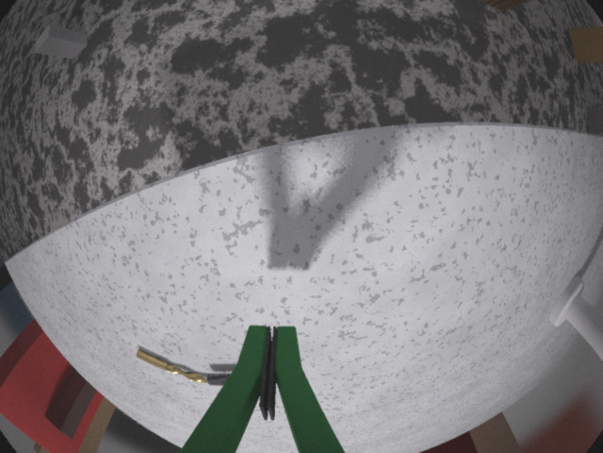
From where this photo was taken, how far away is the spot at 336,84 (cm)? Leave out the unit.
78
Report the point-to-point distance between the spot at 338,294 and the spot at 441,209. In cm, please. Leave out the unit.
7.9
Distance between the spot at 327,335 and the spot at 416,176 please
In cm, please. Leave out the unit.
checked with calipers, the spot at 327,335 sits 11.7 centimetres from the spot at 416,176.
11.7
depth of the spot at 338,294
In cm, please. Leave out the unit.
13.1
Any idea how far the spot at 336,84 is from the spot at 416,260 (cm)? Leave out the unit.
88.3
